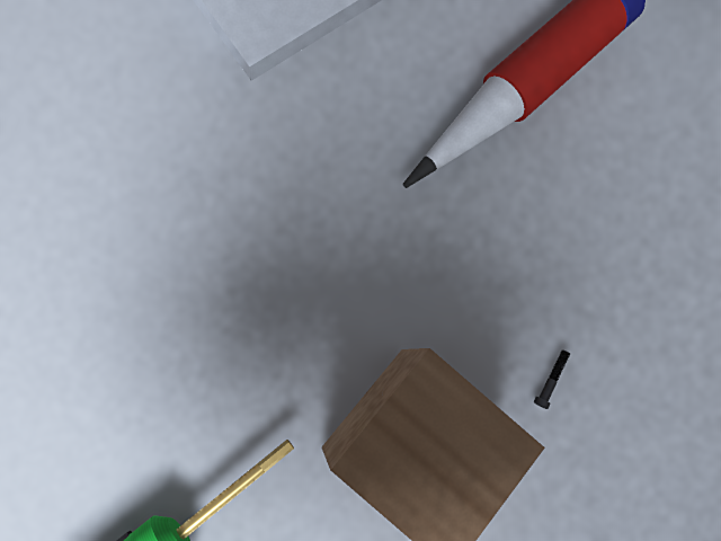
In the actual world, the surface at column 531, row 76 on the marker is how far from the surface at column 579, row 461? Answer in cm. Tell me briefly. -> 11.7 cm or so.
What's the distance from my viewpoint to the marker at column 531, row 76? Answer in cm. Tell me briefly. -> 18.5 cm or so.
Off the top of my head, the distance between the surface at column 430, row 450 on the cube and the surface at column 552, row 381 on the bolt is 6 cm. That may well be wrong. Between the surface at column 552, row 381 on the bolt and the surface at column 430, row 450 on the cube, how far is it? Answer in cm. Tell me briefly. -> It comes to 5.8 cm.
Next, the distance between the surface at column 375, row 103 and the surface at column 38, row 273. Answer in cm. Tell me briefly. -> Straight line: 11.2 cm.
